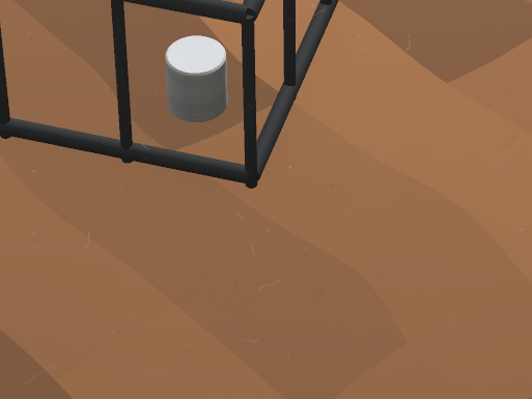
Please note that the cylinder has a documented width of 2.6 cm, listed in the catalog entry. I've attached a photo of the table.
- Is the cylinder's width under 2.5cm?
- no
